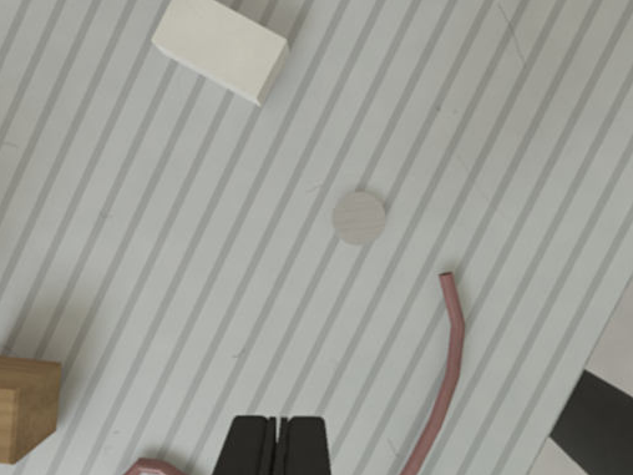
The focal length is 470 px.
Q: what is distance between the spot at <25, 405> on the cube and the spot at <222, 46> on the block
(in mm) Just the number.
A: 154
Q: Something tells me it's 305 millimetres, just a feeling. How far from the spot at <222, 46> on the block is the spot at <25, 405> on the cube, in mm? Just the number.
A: 154
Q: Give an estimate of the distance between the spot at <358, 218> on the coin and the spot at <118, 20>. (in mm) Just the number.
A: 128
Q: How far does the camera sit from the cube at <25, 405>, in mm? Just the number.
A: 174
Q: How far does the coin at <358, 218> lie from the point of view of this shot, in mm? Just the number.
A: 191
